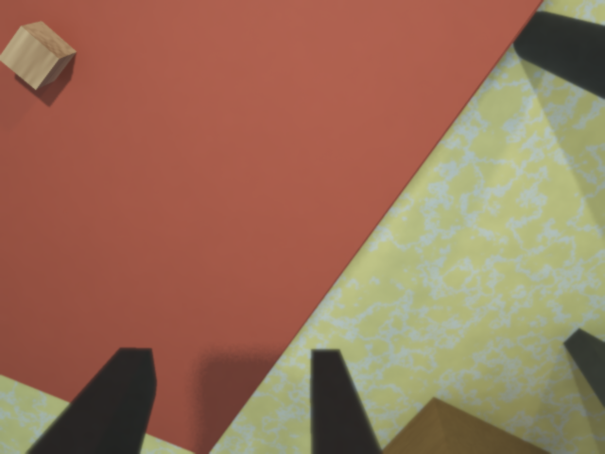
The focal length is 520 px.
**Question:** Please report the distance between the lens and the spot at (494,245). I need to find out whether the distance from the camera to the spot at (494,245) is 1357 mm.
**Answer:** 1185 mm

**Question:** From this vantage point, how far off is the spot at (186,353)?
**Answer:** 340 mm

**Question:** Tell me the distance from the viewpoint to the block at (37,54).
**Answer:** 236 mm

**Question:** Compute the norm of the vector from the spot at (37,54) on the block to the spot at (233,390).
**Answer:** 233 mm

